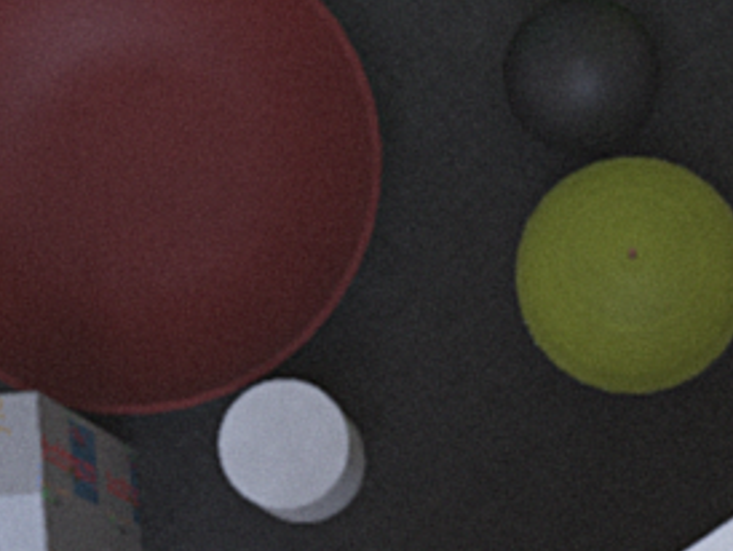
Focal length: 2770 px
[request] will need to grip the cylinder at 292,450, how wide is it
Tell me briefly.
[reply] roughly 5.3 centimetres
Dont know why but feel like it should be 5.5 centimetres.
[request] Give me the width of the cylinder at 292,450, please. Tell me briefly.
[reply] Around 5.3 centimetres, I'd say.
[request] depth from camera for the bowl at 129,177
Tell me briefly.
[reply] Looks like 101.4 centimetres.
